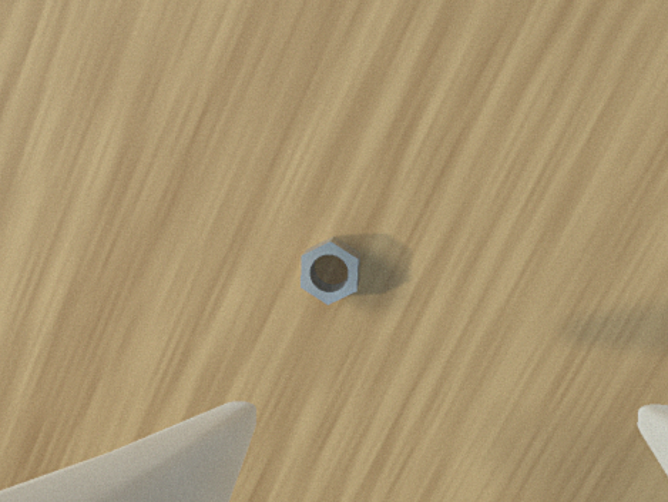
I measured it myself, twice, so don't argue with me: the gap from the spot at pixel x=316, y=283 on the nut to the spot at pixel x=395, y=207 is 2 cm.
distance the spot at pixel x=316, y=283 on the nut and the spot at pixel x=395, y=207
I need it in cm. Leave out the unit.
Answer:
2
